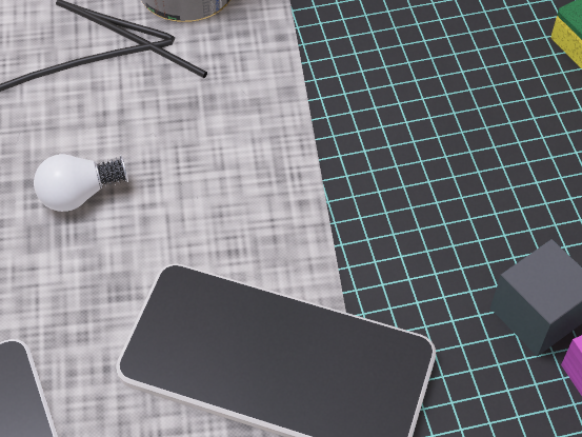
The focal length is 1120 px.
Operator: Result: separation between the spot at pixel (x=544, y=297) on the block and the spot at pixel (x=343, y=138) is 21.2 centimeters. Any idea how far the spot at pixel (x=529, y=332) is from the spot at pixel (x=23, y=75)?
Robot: 43.8 centimeters.
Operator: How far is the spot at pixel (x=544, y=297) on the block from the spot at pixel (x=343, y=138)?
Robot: 21.2 centimeters.
